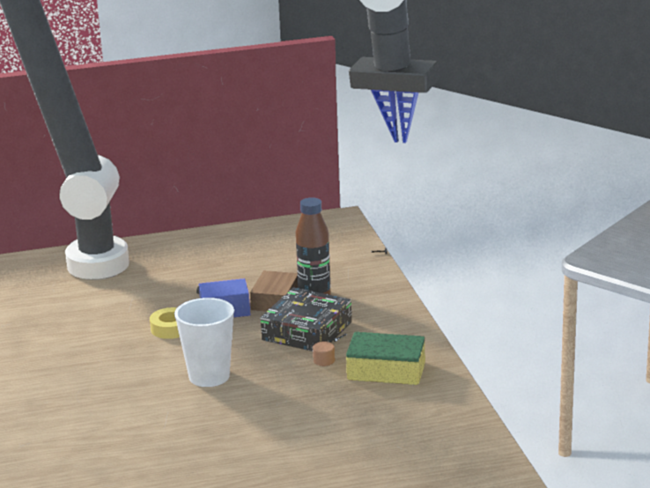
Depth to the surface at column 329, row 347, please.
Approximately 7.1 ft.

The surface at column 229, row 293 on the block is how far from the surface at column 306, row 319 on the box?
Approximately 0.5 ft.

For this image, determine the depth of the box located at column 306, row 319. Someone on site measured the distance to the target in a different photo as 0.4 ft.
Approximately 7.2 ft.

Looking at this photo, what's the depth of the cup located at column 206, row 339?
Approximately 6.8 ft.

